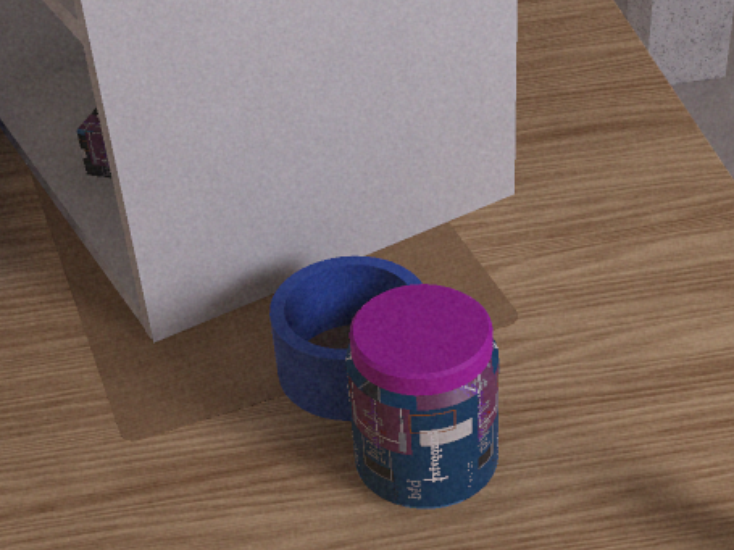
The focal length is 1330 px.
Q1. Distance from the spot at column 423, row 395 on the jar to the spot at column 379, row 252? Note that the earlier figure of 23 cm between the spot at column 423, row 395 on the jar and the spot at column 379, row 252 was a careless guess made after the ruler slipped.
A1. ~24.1 cm

